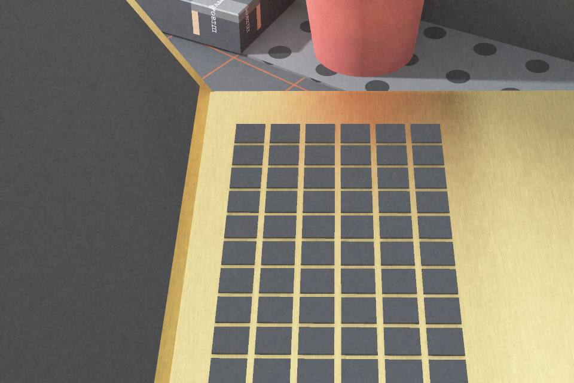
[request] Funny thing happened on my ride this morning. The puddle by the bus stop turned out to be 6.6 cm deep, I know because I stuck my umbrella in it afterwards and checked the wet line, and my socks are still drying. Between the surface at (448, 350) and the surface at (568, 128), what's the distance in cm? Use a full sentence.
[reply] Between the surface at (448, 350) and the surface at (568, 128), the distance is 18 cm.
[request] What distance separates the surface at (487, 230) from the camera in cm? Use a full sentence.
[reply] The surface at (487, 230) sits 58.3 cm from the camera.
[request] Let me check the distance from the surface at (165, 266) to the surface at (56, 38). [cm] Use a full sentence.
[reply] Measured in 3D, the distance from the surface at (165, 266) to the surface at (56, 38) is 11.7 cm.
